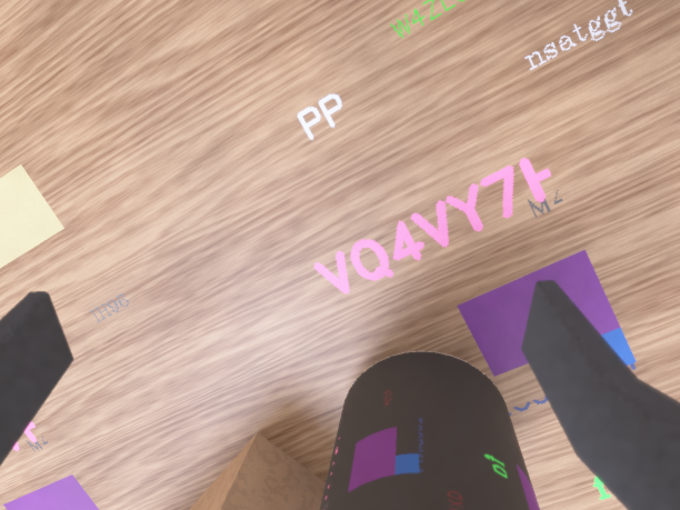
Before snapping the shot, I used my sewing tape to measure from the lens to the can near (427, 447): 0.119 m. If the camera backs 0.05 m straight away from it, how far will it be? That comes to 0.169 m.
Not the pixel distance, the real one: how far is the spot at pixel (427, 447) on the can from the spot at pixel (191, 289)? The 3D distance between the spot at pixel (427, 447) on the can and the spot at pixel (191, 289) comes to 0.101 m.
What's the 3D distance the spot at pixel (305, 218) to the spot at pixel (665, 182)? A string stretched from the spot at pixel (305, 218) to the spot at pixel (665, 182) would measure 0.111 m.
